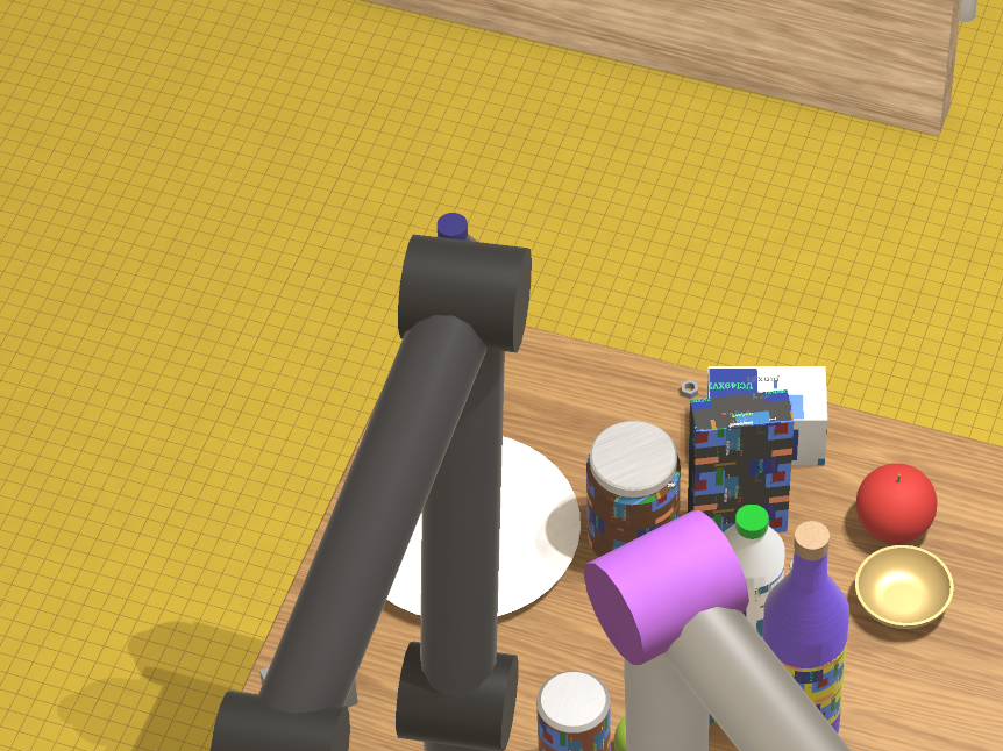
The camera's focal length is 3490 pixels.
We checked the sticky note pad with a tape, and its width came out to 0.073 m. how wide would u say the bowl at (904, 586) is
0.09 m

